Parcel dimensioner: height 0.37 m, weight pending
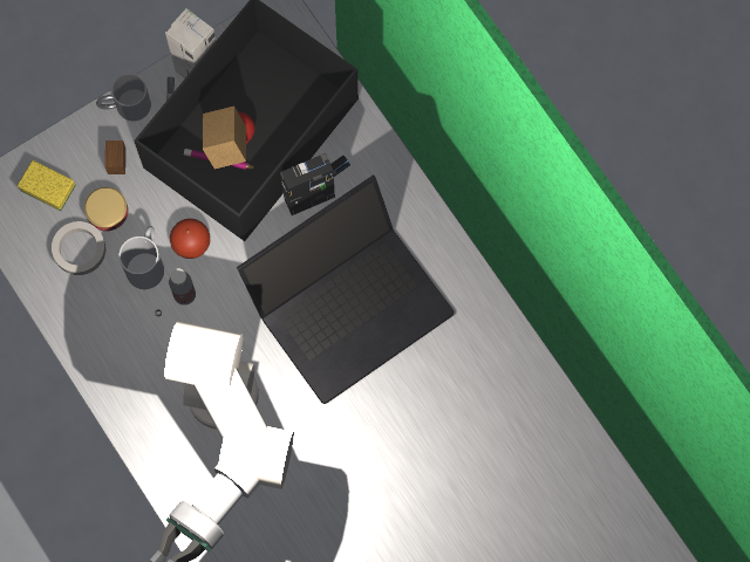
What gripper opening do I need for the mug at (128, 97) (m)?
0.09
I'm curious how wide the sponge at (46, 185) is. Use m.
0.06
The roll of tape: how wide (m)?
0.11
